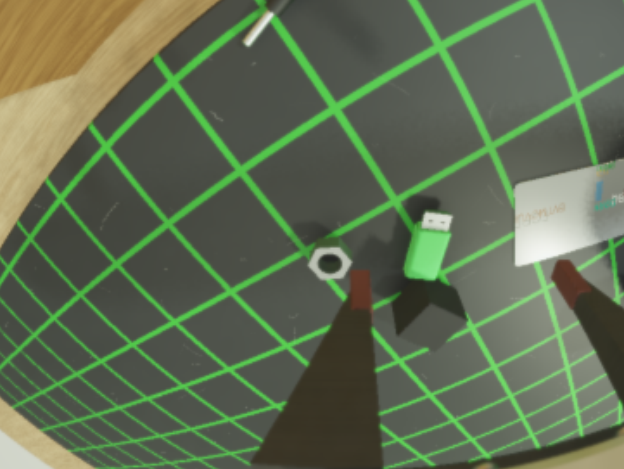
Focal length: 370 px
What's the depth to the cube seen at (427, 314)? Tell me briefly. Along the camera's viewing axis, the cube seen at (427, 314) is 17.8 centimeters out.
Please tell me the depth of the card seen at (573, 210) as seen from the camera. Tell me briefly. The camera sees the card seen at (573, 210) at a depth of 17.2 centimeters.
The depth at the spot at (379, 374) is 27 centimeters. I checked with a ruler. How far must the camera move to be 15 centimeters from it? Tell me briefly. That comes to 12 centimeters.
